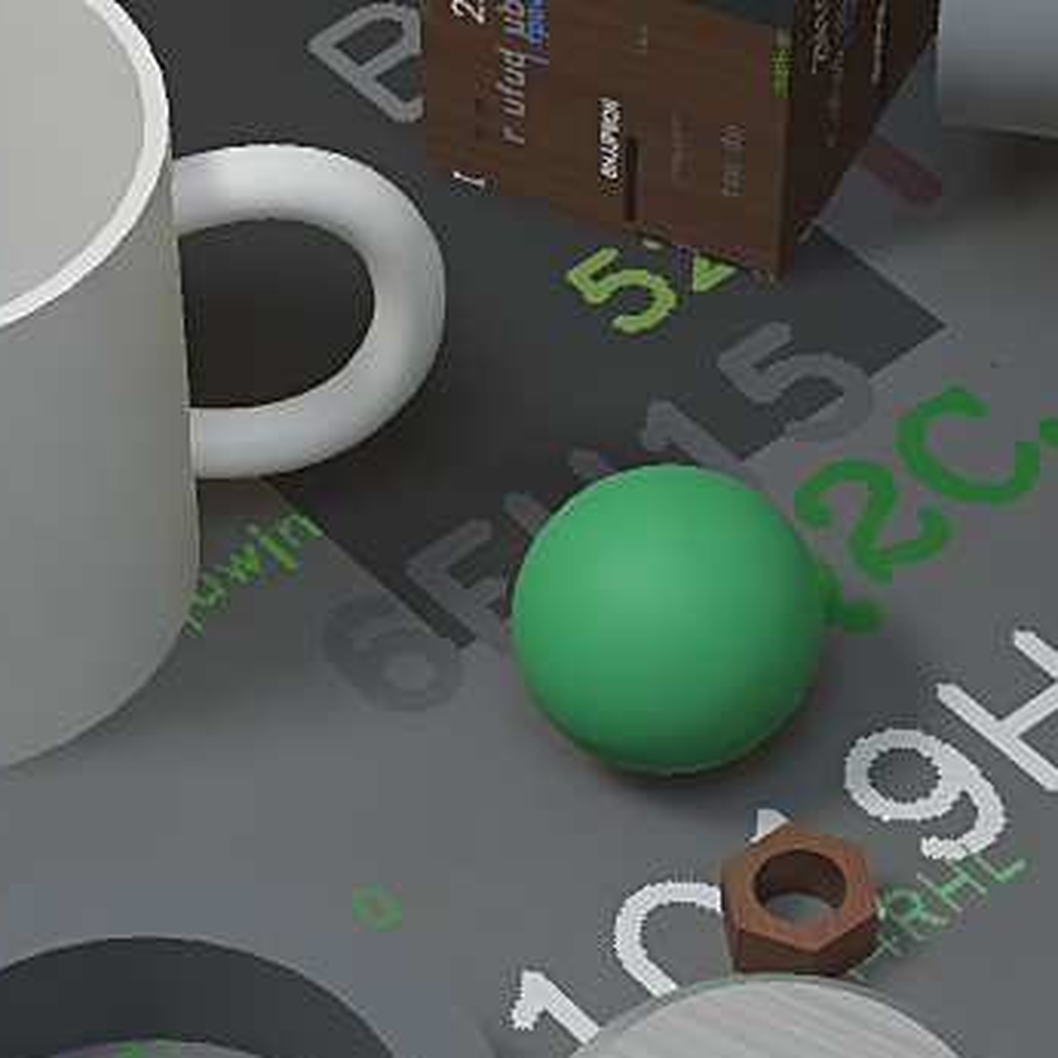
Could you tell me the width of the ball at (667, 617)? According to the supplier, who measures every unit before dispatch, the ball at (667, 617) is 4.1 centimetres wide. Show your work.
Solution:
Actual size = 4.1 cm (given)
So the width is 4.1 cm.
